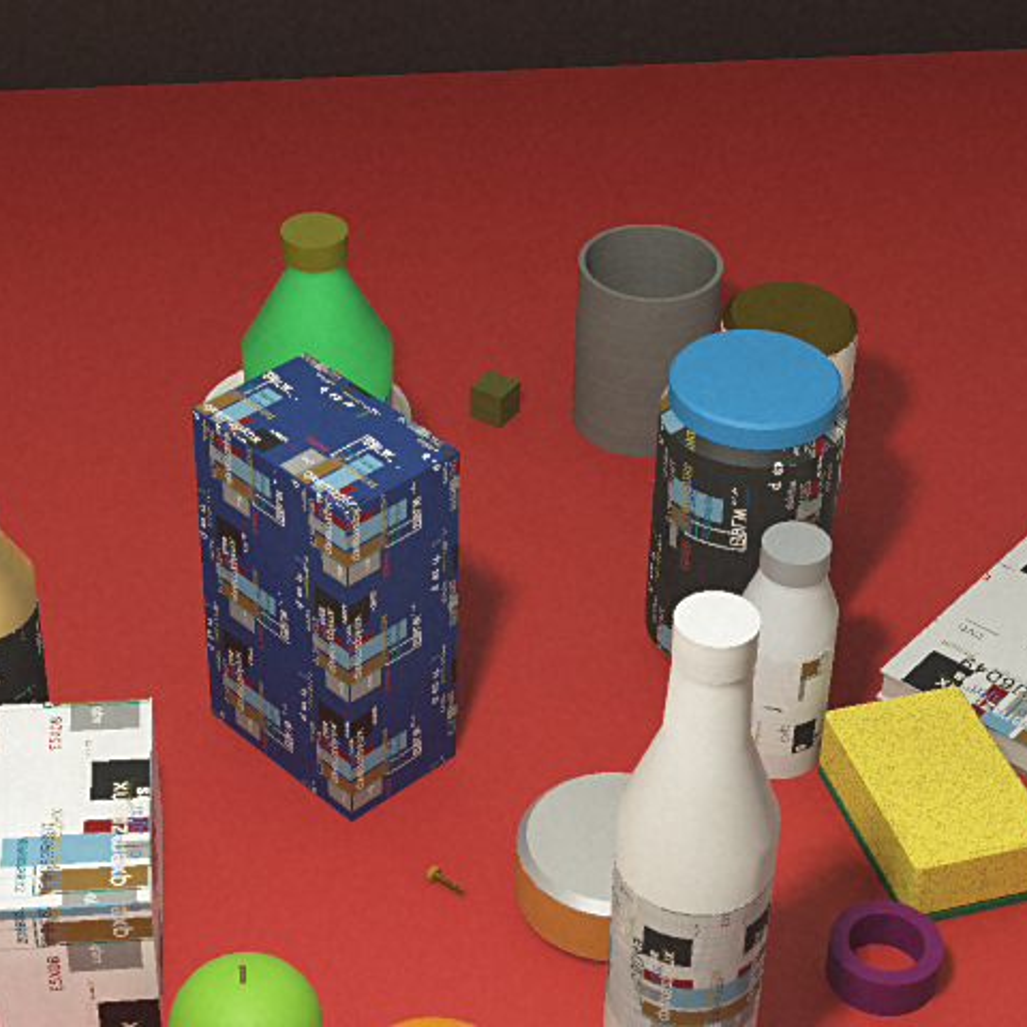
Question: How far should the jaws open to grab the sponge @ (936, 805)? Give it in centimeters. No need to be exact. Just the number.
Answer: 7

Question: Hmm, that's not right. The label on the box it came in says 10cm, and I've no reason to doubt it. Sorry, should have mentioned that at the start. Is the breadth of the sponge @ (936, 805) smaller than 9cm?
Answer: No.

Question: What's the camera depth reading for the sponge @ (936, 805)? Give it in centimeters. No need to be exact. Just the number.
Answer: 149

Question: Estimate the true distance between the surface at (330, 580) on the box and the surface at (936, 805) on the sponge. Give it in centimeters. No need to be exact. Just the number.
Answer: 37

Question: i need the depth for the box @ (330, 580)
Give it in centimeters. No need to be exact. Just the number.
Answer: 143

